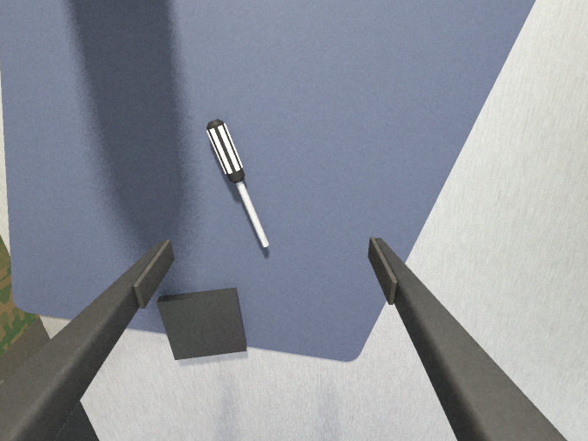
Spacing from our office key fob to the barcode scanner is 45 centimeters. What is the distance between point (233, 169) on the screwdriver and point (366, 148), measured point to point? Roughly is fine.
11 centimeters

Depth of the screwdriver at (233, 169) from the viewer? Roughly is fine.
24 centimeters

